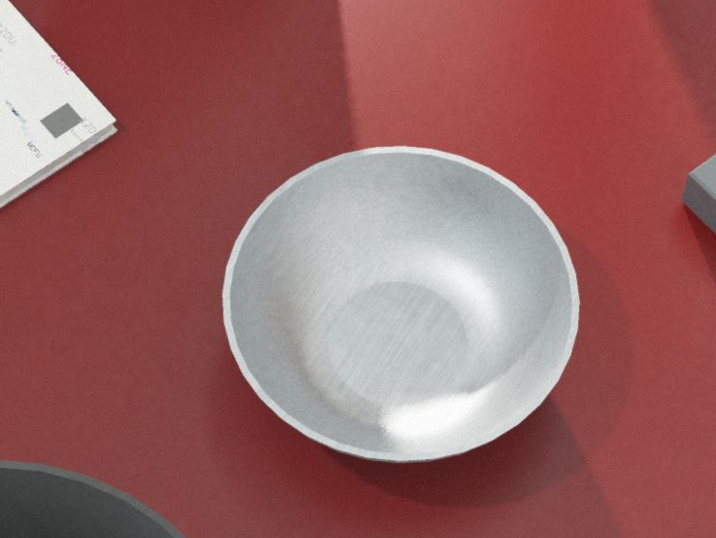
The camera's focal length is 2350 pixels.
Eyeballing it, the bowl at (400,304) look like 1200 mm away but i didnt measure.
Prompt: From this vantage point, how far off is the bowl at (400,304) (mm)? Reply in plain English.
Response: 1030 mm from the camera.

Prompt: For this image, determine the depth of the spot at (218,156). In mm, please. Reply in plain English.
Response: Around 1070 mm.

